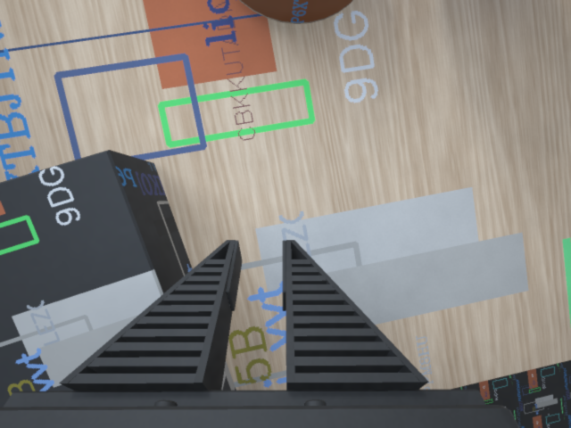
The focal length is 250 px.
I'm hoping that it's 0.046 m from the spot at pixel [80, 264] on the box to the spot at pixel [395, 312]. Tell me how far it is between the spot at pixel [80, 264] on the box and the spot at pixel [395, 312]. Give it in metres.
Approx. 0.154 m

